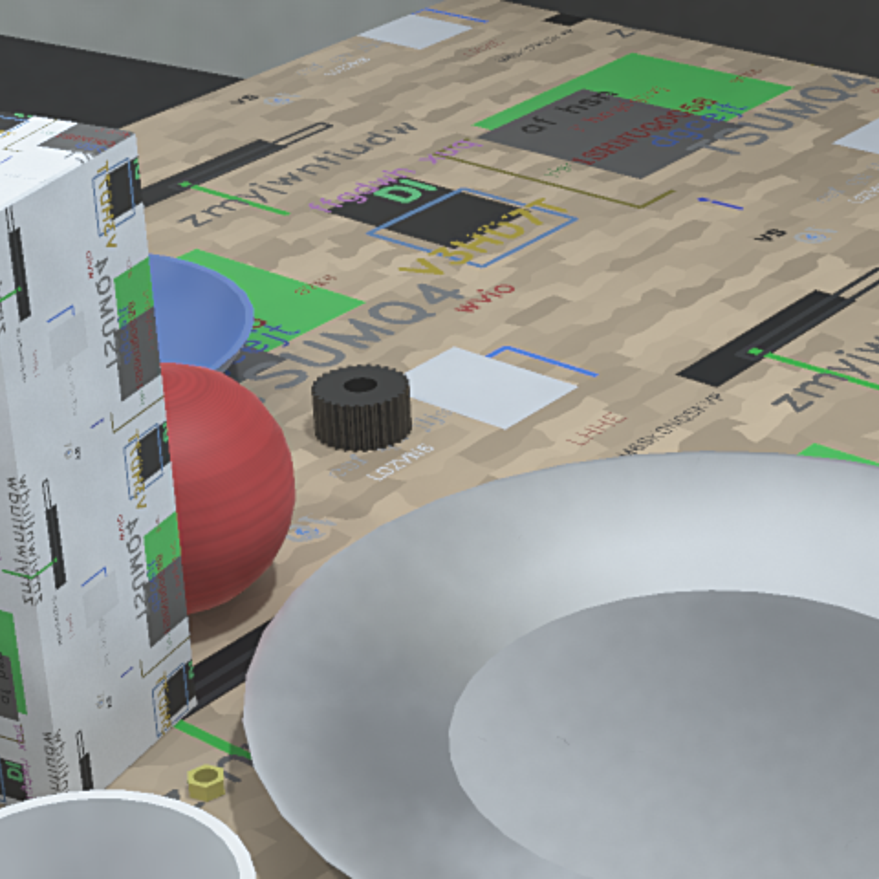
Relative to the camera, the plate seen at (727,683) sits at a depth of 71 cm.
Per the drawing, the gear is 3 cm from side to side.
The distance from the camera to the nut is 61 cm.
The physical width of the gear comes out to 3 cm.
